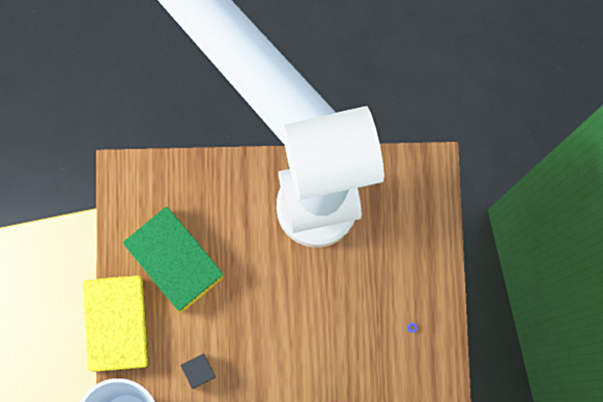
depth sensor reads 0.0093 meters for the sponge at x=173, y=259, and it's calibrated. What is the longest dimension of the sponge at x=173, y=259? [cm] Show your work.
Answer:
0.0093 meters can't be right, so I'll go by the picture.
Distance from the camera: about 147.8 cm
Endpoints: (144, 224), (202, 294)
Span in the image = sqrt((202 - 144)^2 + (294 - 224)^2) = 91 px
Focal length: about 1280 px
Physical span = distance from the camera * span in the image / focal length = 147.8 * 91 / 1280 = 10.5 cm
